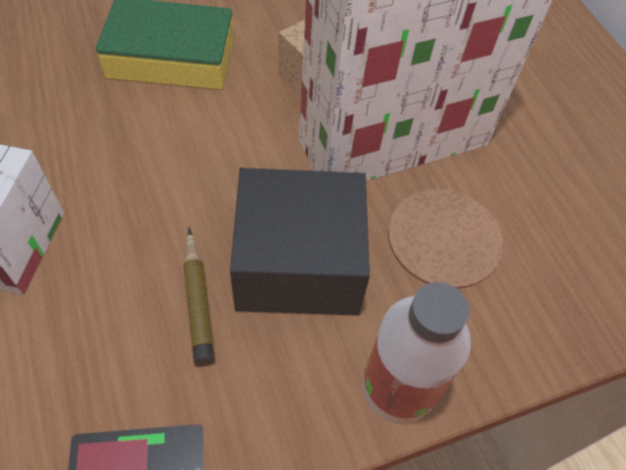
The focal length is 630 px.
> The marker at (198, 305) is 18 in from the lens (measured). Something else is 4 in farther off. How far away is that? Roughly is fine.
22 in
